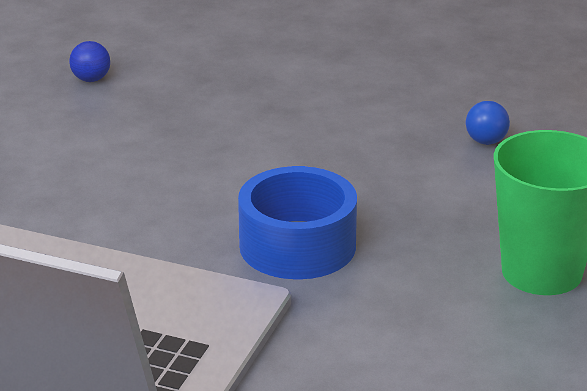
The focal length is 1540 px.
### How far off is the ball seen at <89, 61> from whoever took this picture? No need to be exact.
~149 cm.

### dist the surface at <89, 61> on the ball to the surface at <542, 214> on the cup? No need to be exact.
~53 cm.

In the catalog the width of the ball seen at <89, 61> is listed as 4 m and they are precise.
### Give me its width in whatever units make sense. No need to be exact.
About 4 cm, going by the photo. Is 4 m a typo?

